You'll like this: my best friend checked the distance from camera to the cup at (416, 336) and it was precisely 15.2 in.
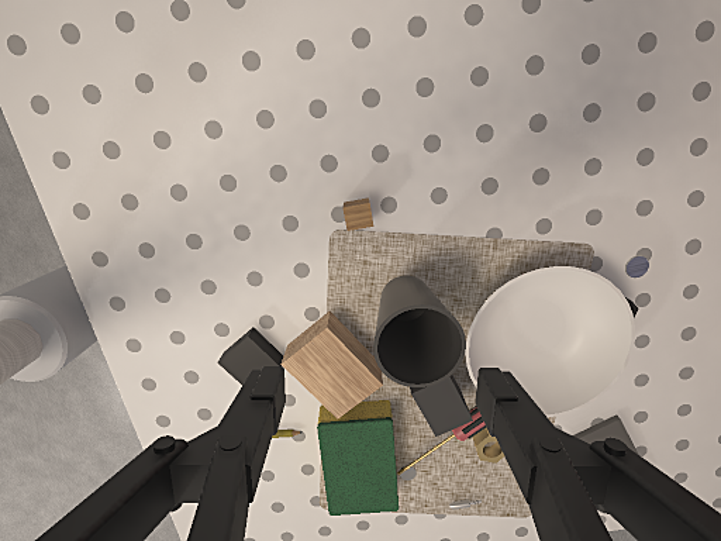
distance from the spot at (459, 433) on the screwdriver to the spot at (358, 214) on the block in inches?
9.8 in
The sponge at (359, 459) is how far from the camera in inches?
16.7 in
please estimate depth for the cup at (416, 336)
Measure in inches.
15.2 in
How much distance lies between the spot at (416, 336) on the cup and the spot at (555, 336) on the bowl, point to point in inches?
5.7 in
